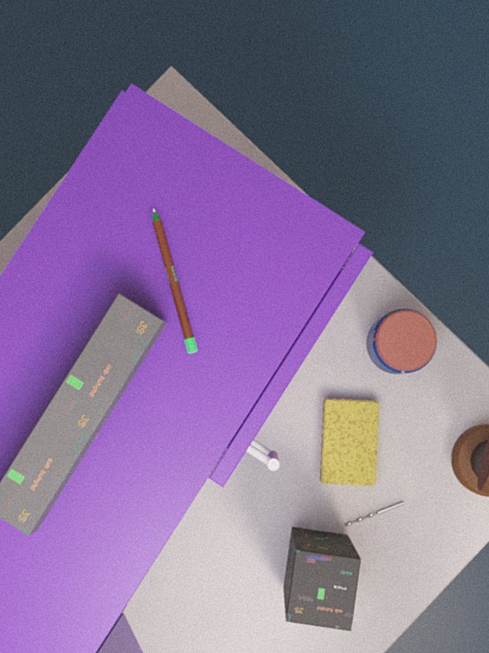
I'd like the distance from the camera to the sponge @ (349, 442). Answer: The depth is 136.9 centimeters.
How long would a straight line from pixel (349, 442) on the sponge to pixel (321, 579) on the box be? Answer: Straight line: 22 centimeters.
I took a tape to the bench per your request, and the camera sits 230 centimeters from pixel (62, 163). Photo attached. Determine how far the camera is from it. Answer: That's 230 centimeters.
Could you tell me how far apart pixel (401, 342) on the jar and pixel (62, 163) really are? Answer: It comes to 119.8 centimeters.
